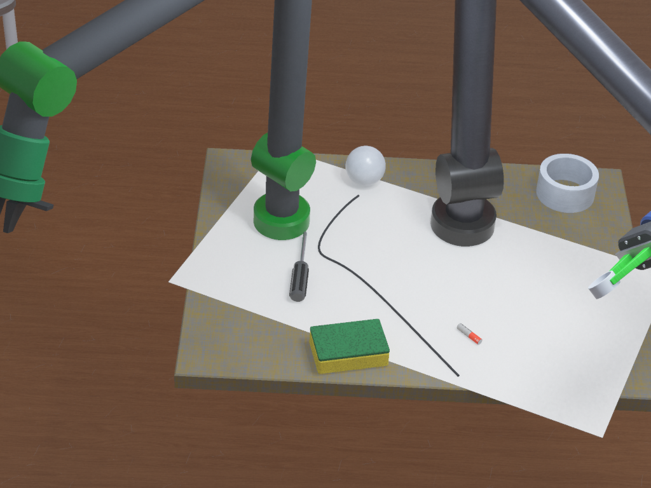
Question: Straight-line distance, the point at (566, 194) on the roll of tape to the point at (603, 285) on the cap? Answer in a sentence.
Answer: Going straight from the point at (566, 194) on the roll of tape to the point at (603, 285) on the cap covers 58 centimetres.

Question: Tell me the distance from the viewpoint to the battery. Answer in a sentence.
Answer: The scene depth at the battery is 218 centimetres.

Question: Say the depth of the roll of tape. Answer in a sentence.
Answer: The roll of tape has a depth from the camera of 239 centimetres.

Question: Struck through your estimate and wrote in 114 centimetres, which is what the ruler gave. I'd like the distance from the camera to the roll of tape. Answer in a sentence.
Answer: The camera is separated from the roll of tape by 114 centimetres.

